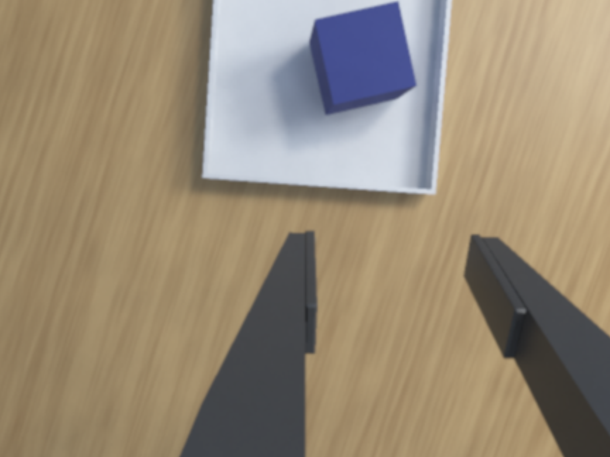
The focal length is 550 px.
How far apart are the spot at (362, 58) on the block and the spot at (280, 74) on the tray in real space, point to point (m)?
About 0.051 metres.
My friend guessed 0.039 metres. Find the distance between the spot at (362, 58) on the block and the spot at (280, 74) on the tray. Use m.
About 0.051 metres.
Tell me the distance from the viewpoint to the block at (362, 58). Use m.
About 0.233 metres.
